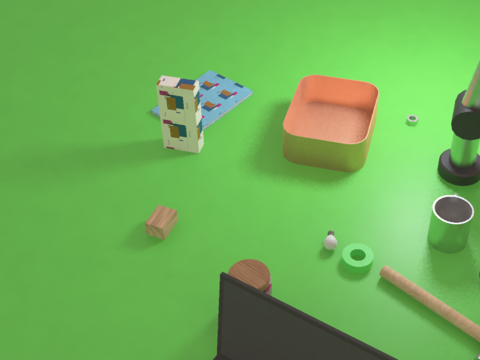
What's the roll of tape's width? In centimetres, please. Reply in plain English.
Just about 6 centimeters.
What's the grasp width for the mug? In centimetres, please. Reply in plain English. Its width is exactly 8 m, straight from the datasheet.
8 m can't be right. It looks like about 8 centimeters.
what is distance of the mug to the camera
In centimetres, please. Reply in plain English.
Looks like 160 centimeters.
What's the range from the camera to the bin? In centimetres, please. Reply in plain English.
Its depth is about 197 centimeters.
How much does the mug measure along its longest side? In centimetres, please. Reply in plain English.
I'd put the mug at 13 centimeters.
